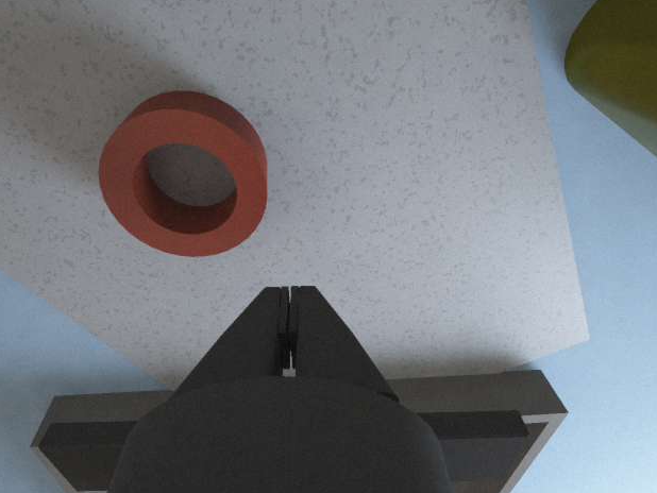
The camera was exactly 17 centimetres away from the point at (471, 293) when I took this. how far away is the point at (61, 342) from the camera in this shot 16.1 centimetres
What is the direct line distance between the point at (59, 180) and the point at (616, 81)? 15.5 centimetres
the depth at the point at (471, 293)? 17 centimetres
